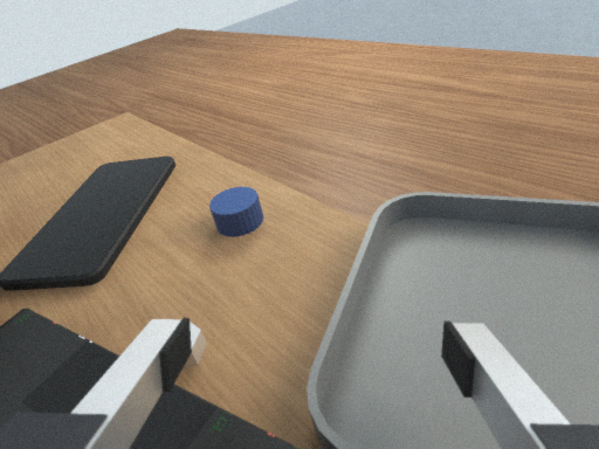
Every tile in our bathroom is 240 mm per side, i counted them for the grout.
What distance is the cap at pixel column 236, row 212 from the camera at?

around 248 mm

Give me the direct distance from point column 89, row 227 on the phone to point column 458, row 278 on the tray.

around 228 mm

